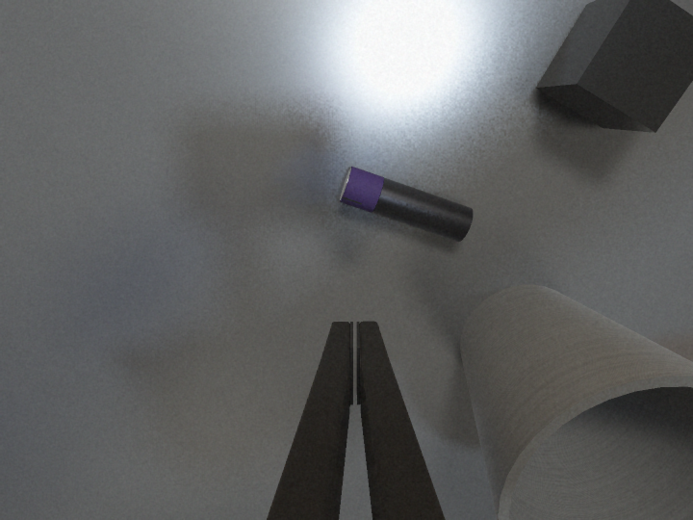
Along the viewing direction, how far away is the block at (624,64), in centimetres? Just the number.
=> 14
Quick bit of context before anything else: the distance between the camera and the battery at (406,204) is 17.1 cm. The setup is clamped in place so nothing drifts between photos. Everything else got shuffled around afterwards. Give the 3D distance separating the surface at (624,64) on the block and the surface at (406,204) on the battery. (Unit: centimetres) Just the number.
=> 8
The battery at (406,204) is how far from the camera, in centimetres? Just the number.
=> 17.1
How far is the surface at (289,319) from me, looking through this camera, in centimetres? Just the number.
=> 20.1
